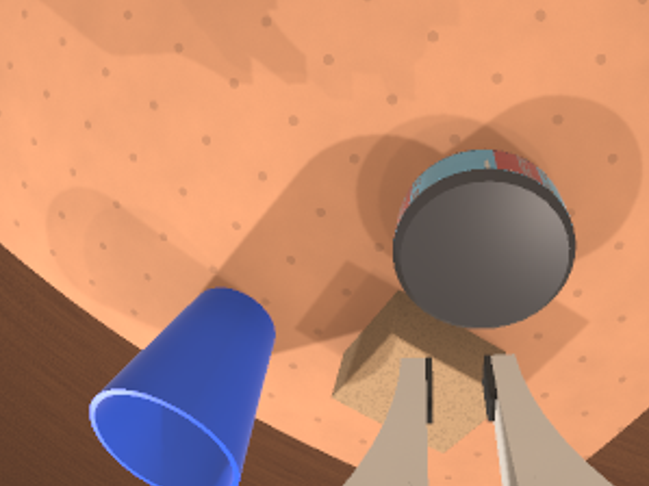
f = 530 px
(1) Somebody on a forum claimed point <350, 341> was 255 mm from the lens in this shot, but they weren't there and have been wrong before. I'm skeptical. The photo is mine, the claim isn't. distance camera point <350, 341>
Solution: 315 mm
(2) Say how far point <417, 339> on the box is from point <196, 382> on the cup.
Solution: 109 mm
